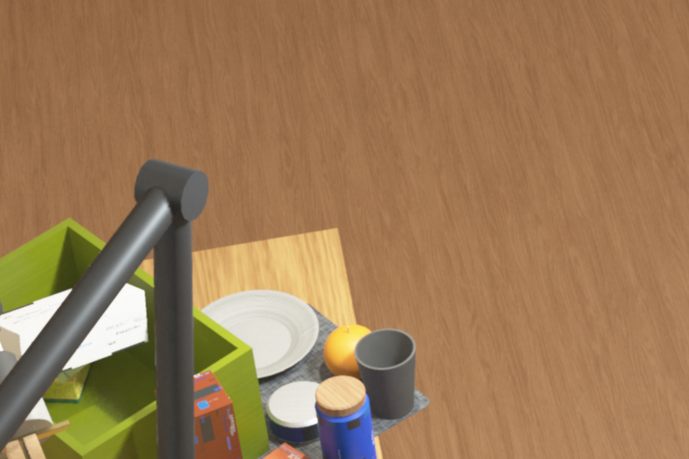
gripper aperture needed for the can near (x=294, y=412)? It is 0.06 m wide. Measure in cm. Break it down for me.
True span ≈ 6.0 cm (from the question)
No estimate is needed, so the answer is 6.0 cm.
